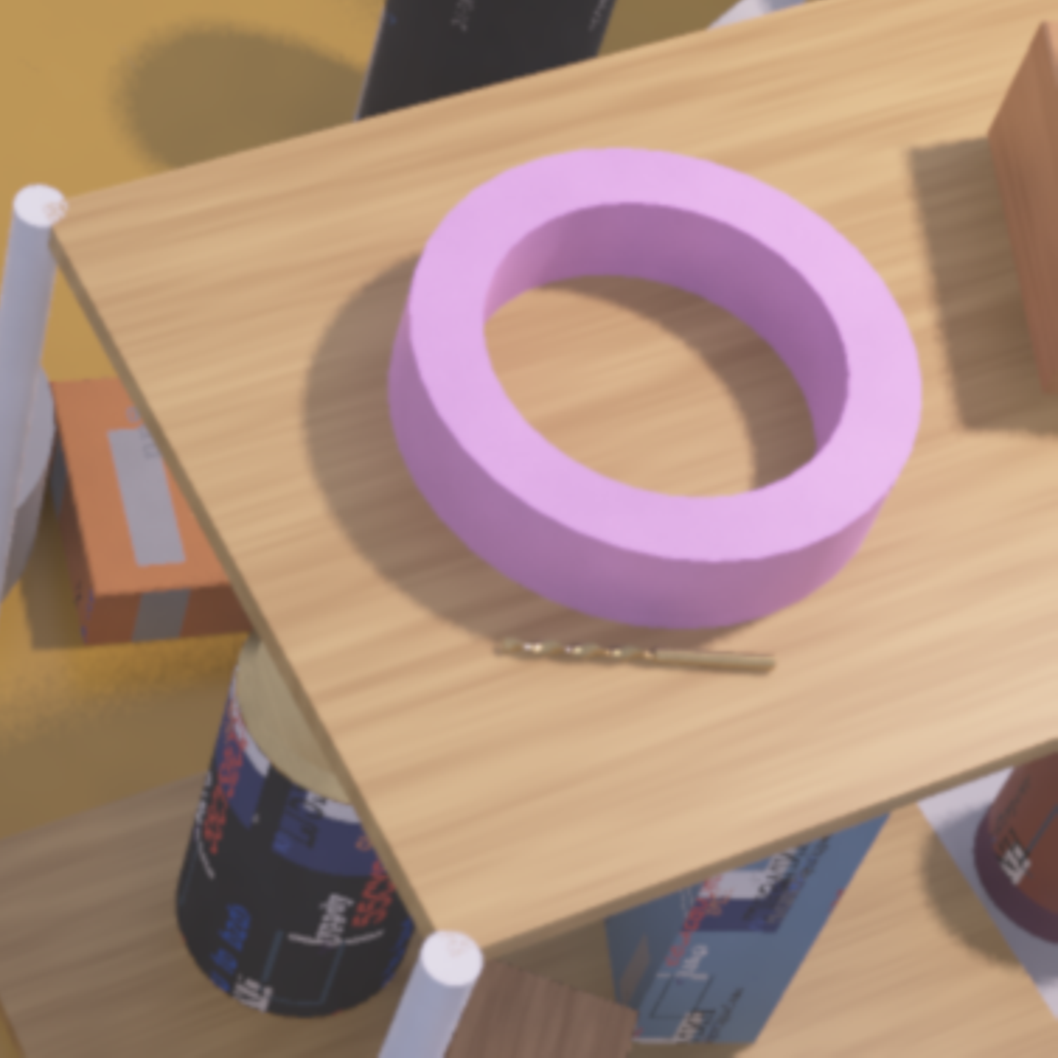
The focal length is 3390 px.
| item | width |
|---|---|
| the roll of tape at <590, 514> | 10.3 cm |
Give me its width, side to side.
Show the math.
Physical size ≈ 10.3 cm (as stated)
No estimate is needed, so the answer is 10.3 cm.
